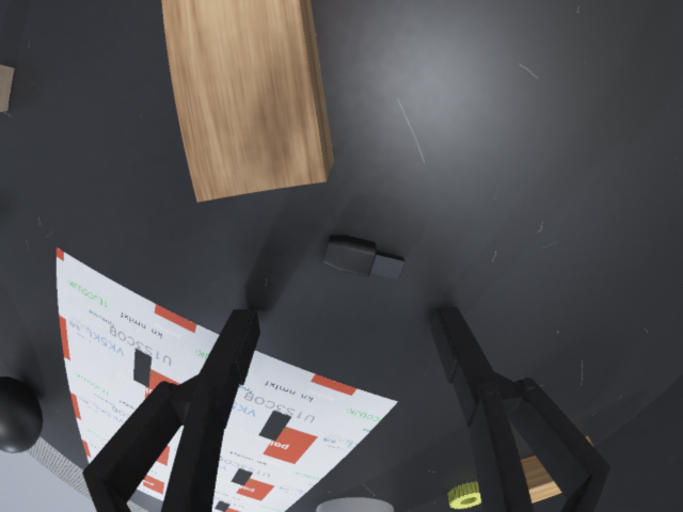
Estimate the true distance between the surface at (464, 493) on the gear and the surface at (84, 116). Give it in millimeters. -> My estimate is 346 mm.
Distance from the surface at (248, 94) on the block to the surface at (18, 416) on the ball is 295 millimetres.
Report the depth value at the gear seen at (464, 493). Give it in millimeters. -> 198 mm.
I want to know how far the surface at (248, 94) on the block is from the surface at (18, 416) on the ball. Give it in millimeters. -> I get 295 mm.
